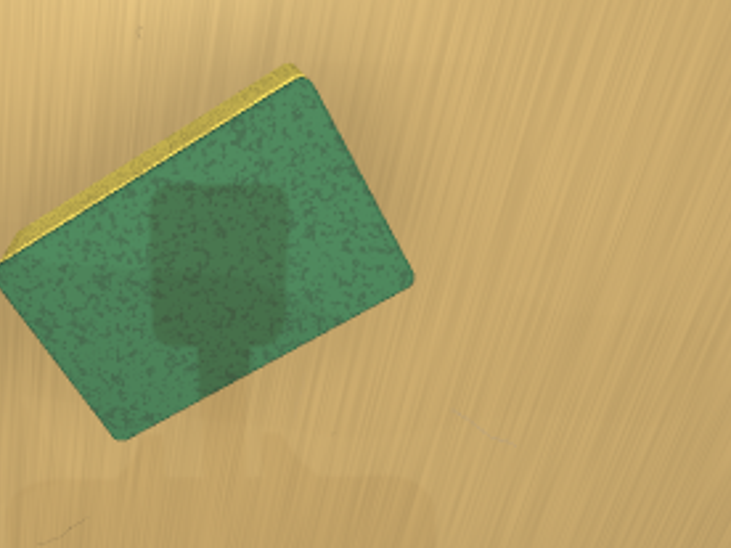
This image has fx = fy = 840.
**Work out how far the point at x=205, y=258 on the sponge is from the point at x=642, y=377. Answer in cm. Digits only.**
16.8

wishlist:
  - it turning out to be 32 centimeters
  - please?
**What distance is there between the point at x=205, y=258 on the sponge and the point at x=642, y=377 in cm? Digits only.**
16.8

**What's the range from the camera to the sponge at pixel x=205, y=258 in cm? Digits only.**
23.2

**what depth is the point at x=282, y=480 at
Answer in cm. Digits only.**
30.6

